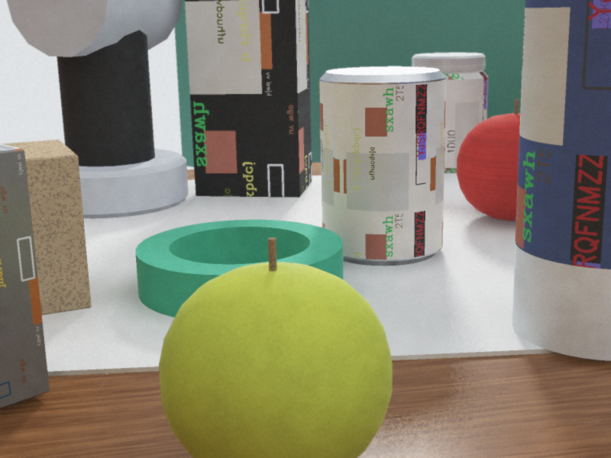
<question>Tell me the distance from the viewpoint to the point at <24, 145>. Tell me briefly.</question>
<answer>It's 44.6 centimeters away.</answer>
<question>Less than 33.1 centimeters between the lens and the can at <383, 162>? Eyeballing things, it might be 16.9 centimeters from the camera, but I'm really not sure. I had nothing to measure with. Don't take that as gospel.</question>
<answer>No.</answer>
